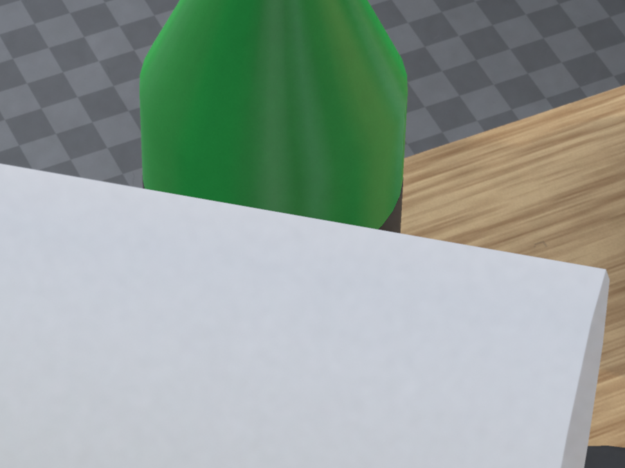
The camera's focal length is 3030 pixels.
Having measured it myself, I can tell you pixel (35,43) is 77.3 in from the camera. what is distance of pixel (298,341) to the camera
17.3 in

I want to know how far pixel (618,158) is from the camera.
41.5 in

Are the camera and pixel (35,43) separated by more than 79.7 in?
no

